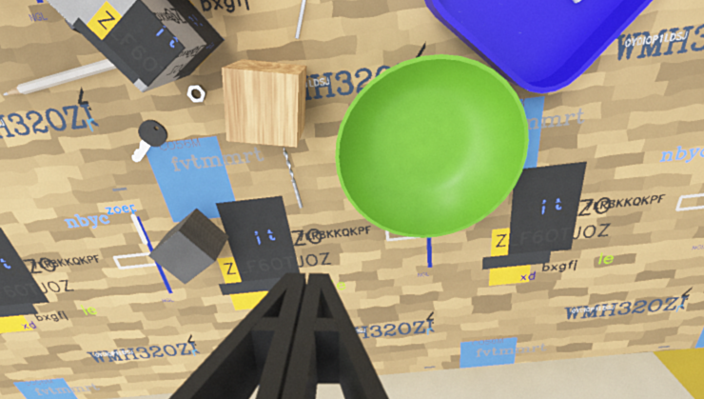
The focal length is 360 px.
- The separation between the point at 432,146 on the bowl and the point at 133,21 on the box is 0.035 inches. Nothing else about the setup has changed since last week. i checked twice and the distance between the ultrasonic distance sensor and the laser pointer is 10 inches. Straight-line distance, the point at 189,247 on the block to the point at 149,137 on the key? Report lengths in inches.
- 4.1 inches.
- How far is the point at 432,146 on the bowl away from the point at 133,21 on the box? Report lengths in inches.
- Roughly 9.4 inches. The 0.035 inches figure must have the wrong number or unit.
